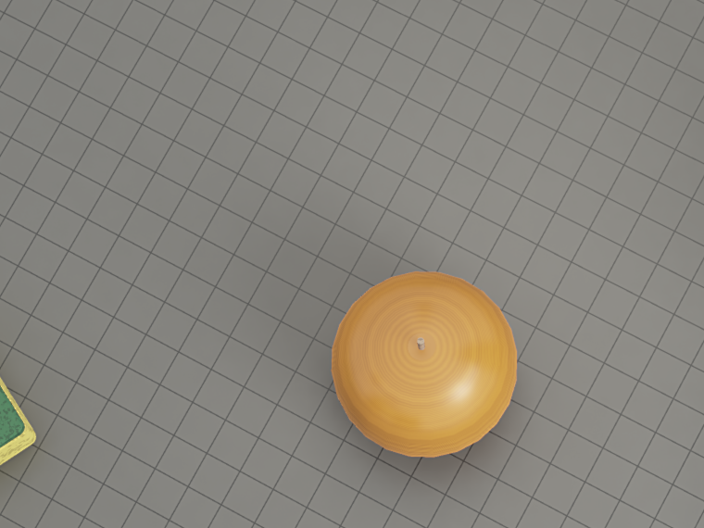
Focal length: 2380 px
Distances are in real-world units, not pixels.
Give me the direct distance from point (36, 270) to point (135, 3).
~11.5 centimetres

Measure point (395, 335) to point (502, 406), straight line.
~4.9 centimetres

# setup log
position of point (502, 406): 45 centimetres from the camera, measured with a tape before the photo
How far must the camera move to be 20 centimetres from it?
25 centimetres

